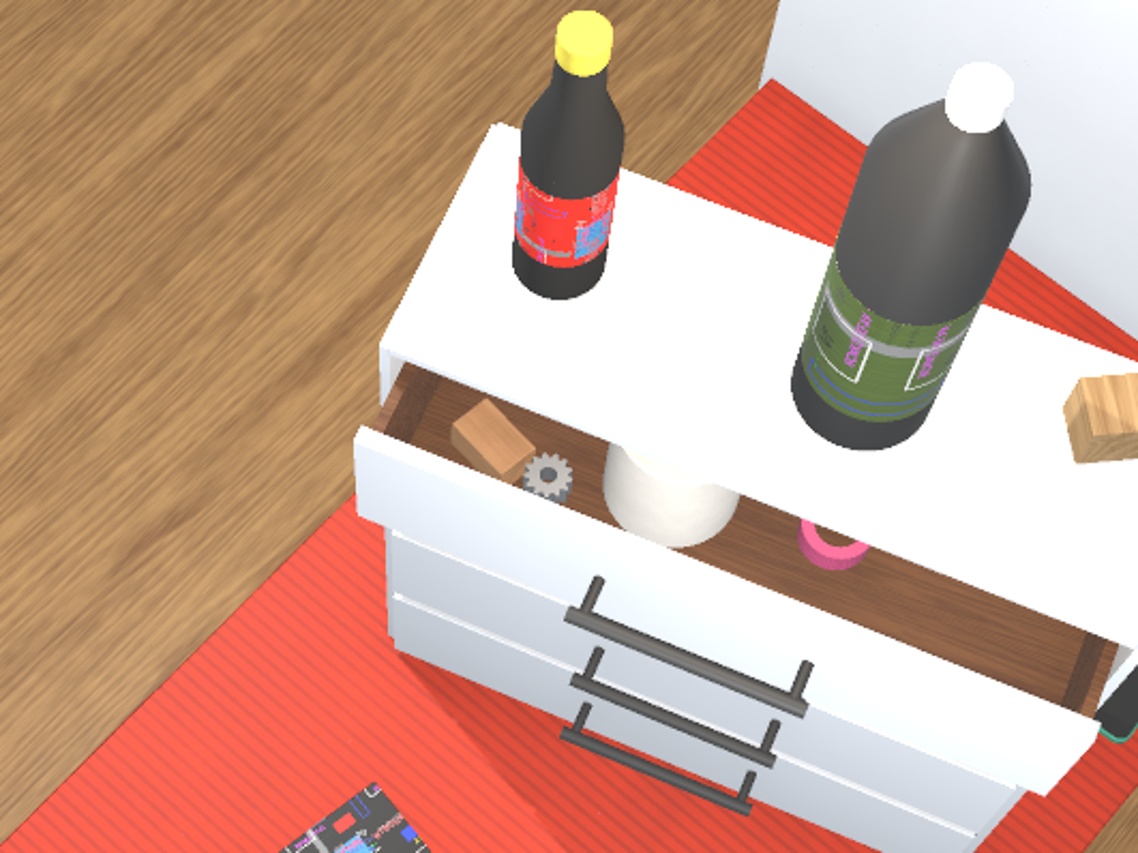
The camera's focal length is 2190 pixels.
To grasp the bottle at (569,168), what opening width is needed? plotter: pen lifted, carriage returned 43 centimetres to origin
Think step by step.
Depth ≈ 125.0 cm
Opposite edges: (519, 150), (620, 159)
Size in the image = √((620 − 519)² + (159 − 150)²) = 101 px
Physical size = depth × size in the image ÷ focal length = 125.0 × 101 ÷ 2190 = 5.8 cm
